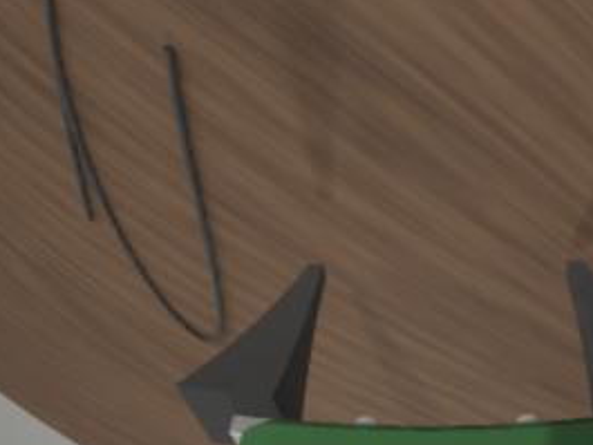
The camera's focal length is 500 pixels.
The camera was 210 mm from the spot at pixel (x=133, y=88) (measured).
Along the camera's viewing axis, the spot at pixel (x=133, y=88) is 210 mm out.
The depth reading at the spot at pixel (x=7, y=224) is 345 mm.
